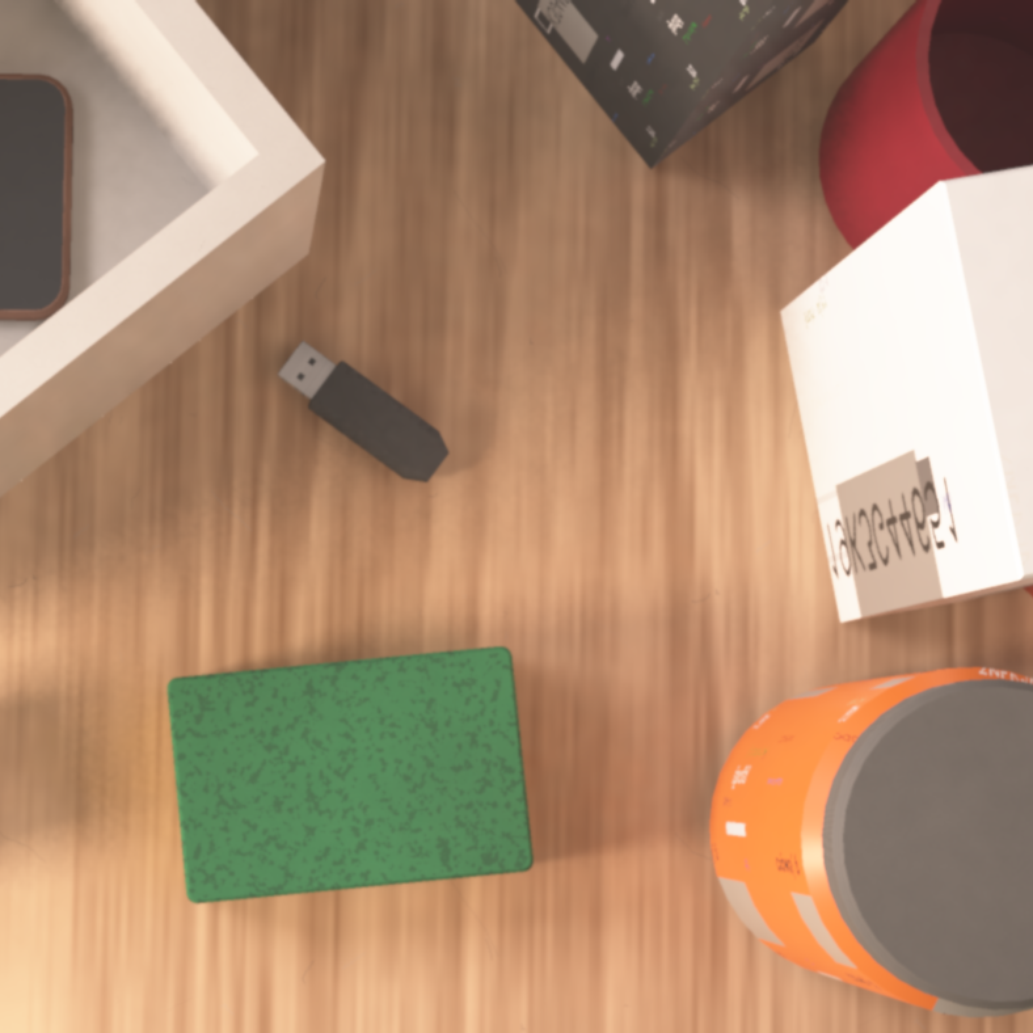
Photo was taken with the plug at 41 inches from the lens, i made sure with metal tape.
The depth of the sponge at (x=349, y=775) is 39 inches.
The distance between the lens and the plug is 41 inches.
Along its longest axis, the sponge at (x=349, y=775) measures 5 inches.
